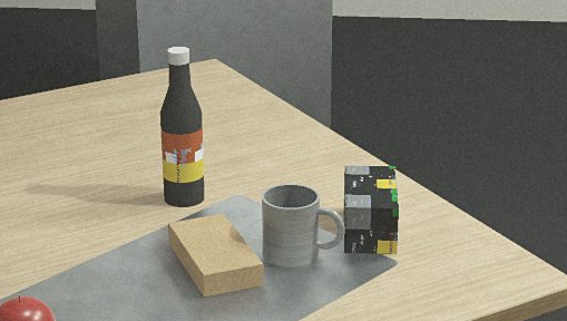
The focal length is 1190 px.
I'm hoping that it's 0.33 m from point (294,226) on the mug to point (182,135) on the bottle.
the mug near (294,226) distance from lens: 1.54 m.
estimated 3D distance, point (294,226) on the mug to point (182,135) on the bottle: 0.24 m.
